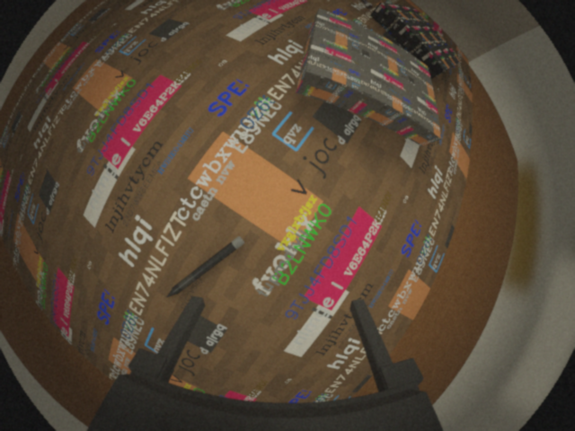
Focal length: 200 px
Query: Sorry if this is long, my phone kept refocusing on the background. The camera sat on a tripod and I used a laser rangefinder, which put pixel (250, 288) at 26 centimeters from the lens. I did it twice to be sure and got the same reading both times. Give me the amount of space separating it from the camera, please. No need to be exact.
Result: 26 centimeters
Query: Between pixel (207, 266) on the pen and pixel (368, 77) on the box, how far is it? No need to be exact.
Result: 37 centimeters
